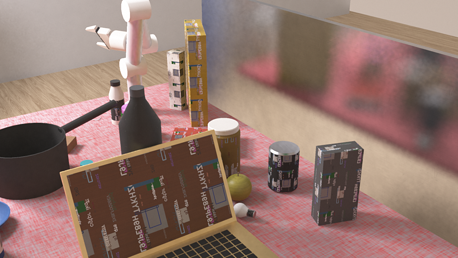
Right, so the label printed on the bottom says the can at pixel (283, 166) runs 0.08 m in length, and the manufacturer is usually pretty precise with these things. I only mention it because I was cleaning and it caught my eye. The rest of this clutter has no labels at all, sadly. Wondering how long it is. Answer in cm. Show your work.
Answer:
Physical size = 8.0 cm (your figure)
Answer: 8.0 cm
